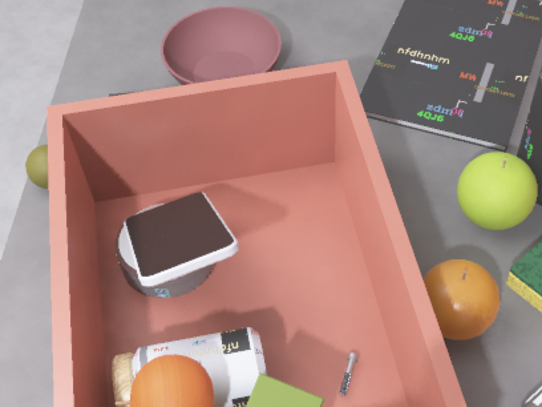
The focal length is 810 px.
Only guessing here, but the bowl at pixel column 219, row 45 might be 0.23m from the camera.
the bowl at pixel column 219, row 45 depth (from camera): 0.91m
